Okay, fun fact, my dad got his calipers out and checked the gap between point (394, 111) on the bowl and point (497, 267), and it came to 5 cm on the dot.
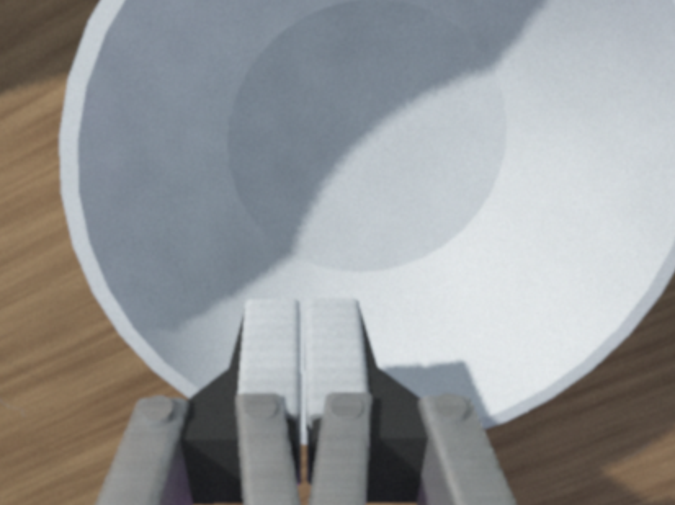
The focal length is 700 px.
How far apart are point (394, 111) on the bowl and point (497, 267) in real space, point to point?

5 cm

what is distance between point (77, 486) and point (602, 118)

19.2 cm

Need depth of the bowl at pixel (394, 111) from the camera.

17.7 cm

